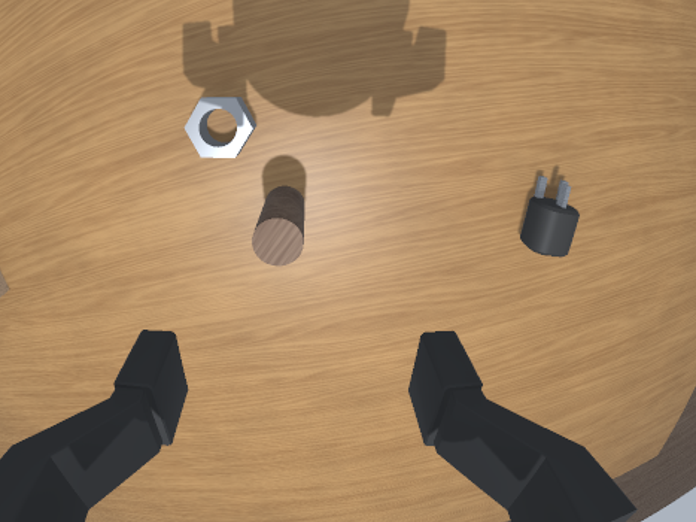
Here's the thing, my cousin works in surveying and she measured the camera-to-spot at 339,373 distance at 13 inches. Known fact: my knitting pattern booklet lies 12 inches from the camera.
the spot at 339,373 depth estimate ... 13 inches.
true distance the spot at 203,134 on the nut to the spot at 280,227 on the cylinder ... 3 inches.
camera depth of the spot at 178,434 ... 14 inches.
